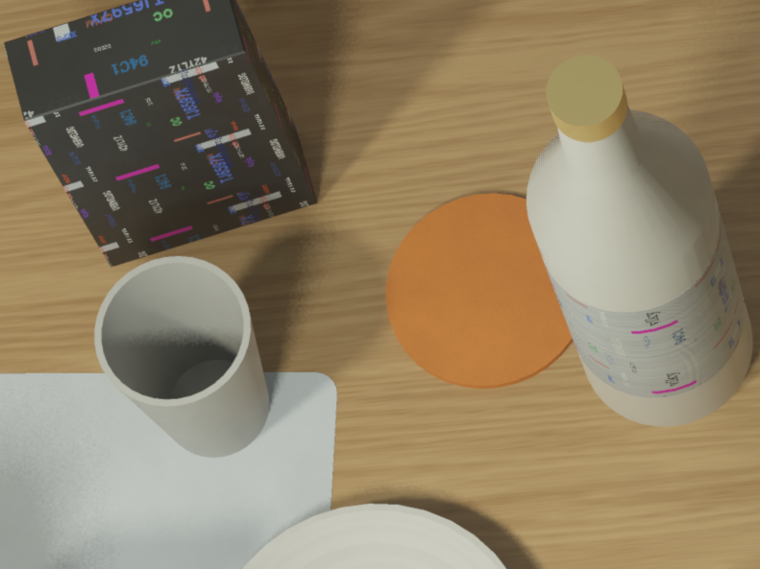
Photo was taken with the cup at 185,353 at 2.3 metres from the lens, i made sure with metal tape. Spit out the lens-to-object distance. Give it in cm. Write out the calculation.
Distance from the camera = 230.0 cm (from the question)
So the depth is 230.0 cm.
